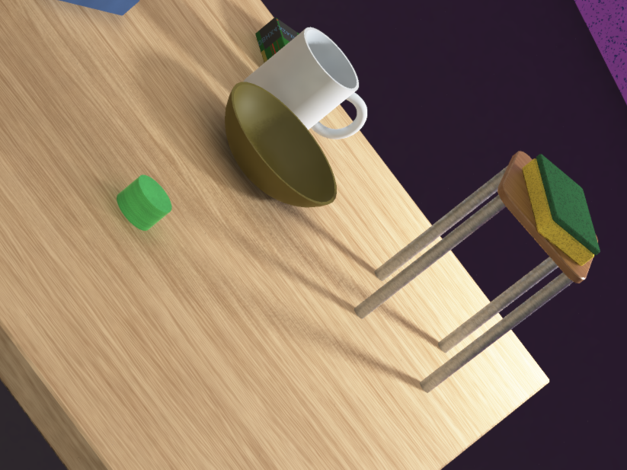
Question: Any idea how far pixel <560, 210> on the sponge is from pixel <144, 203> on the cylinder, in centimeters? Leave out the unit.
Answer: 41

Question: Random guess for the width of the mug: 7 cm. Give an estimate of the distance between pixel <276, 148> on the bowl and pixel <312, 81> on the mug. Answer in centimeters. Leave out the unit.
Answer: 7

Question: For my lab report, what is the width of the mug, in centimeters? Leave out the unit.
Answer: 11

